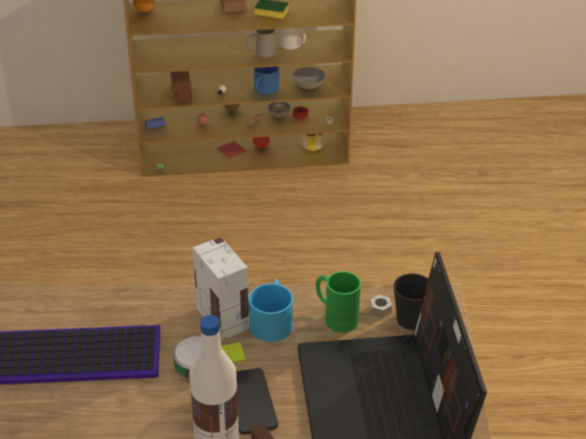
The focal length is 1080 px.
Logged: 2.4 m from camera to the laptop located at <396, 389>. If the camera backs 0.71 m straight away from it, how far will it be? 3.11 m.
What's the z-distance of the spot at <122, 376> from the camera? 2.43 m.
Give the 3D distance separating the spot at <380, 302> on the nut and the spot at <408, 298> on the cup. 0.14 m.
